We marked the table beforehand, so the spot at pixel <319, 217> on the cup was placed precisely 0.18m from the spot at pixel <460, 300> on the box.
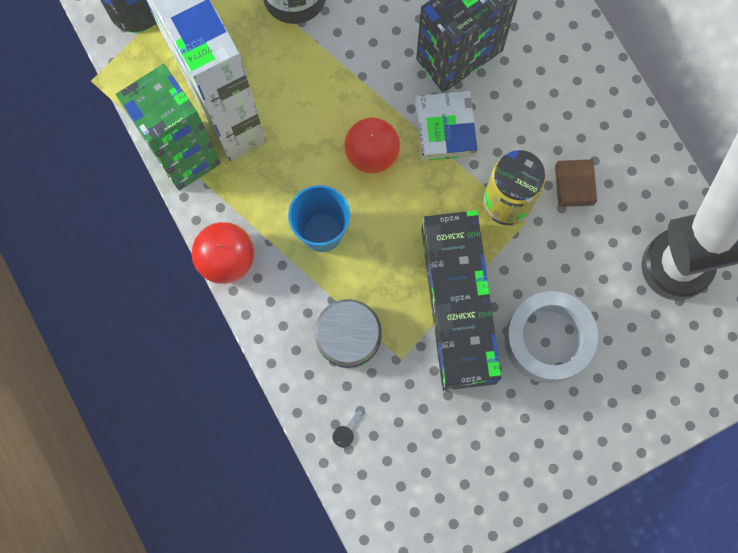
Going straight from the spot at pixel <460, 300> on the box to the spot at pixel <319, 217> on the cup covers 0.18m.
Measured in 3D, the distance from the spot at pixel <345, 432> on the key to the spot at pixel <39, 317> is 0.69m.
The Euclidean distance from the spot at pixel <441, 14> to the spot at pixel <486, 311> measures 0.29m.
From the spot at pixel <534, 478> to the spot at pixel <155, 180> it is 0.5m.
